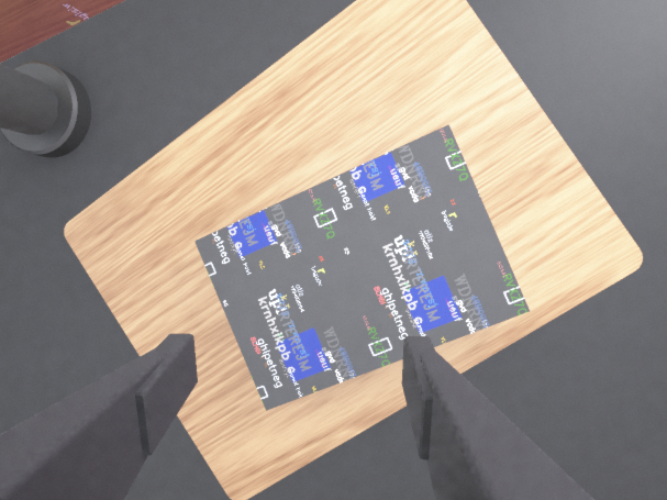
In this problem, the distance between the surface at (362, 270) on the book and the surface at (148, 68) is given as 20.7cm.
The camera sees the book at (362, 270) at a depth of 24.7cm.
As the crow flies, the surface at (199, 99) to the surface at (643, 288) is 31.2cm.
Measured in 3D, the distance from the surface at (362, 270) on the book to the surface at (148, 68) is 20.7cm.
